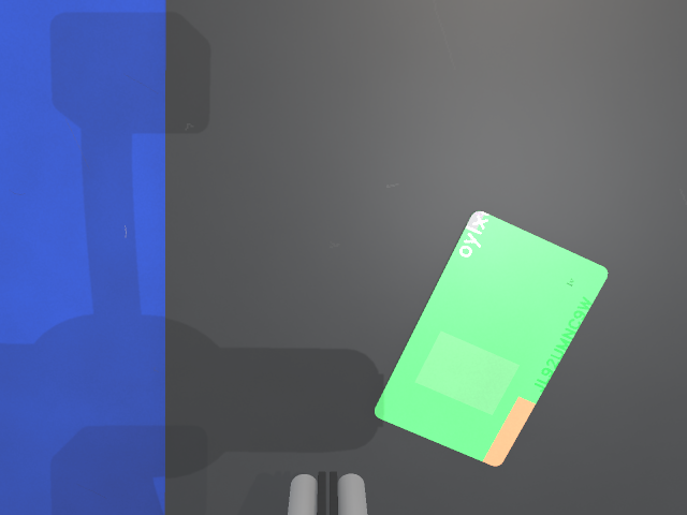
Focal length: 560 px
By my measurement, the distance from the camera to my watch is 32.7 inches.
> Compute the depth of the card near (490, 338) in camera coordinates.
Estimated at 8 inches.
